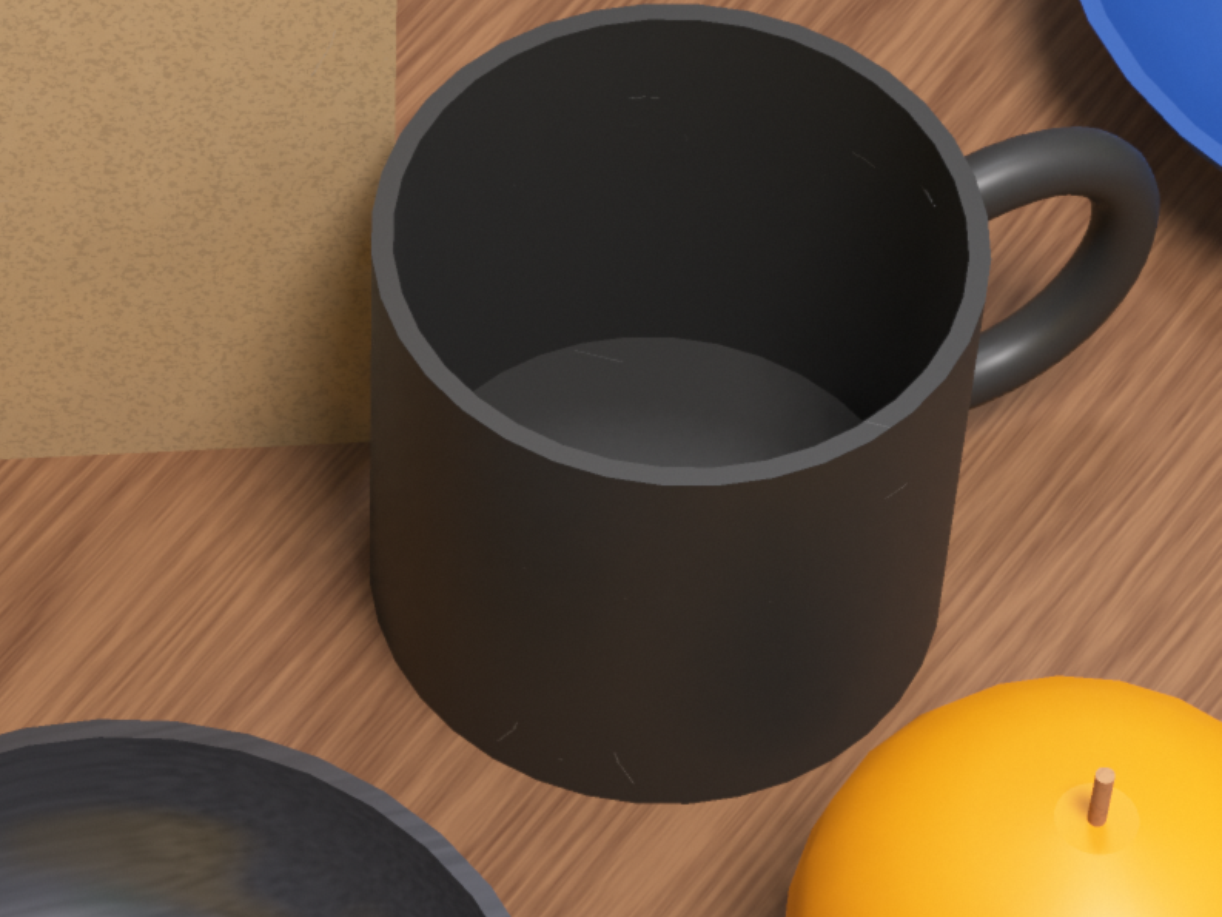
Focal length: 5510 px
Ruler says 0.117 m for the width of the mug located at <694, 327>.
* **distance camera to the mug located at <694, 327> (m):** 1.098
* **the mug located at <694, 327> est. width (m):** 0.117
